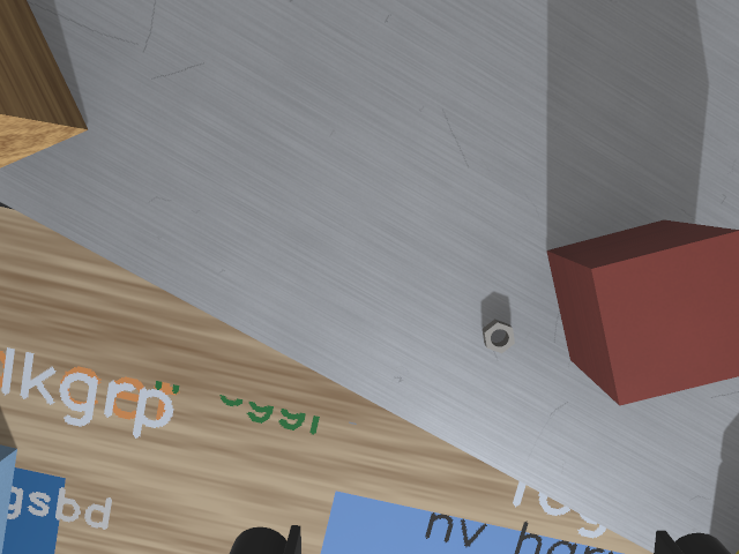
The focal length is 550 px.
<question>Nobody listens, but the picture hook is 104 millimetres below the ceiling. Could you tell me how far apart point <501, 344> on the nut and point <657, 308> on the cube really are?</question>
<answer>54 millimetres</answer>
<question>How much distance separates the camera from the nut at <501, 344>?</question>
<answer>191 millimetres</answer>
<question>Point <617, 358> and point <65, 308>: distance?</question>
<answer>181 millimetres</answer>
